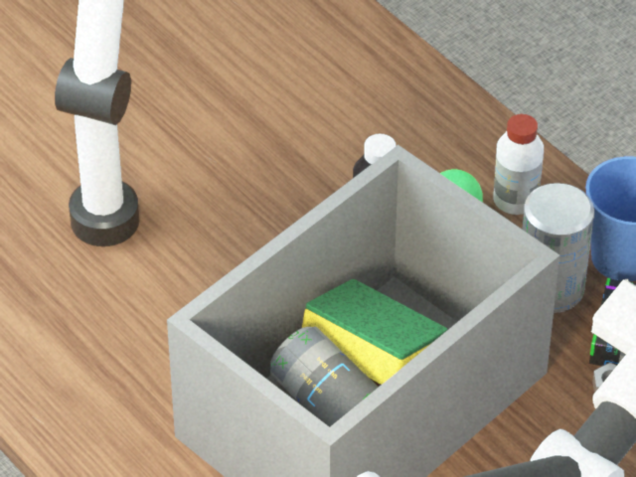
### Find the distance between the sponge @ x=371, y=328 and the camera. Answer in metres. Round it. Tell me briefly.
The camera is 2.3 m from the sponge @ x=371, y=328.

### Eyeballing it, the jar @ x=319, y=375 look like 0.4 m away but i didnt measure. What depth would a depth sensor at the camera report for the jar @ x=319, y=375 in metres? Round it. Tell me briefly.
Looks like 2.2 m.

